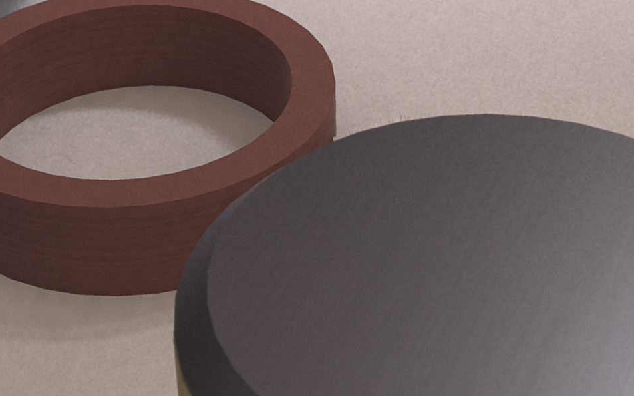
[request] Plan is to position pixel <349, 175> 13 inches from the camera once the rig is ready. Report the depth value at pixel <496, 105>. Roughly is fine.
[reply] 16 inches or so.
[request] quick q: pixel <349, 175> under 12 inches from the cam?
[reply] Yes
